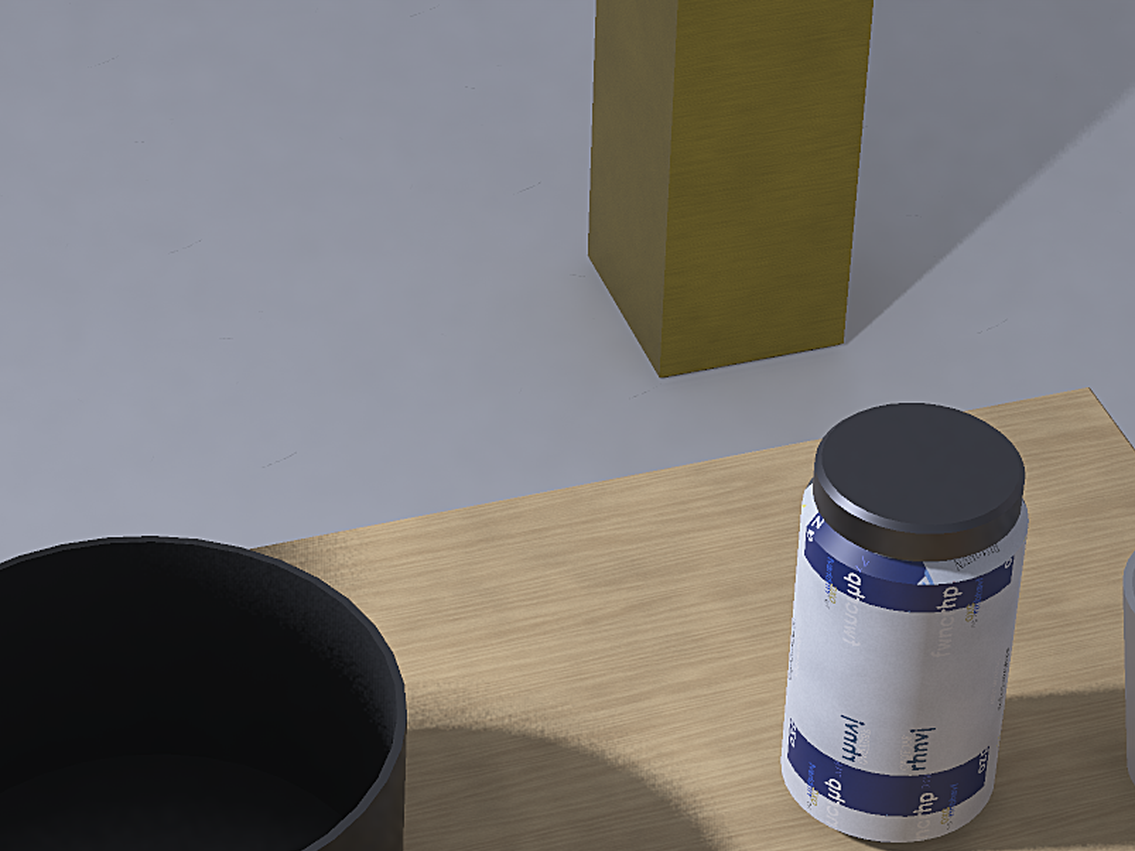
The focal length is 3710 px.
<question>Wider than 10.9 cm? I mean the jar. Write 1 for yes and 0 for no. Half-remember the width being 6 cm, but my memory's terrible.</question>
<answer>0.</answer>
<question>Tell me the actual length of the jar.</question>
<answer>14.7 cm.</answer>
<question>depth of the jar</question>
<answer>116.4 cm.</answer>
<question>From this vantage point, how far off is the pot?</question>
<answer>124.3 cm.</answer>
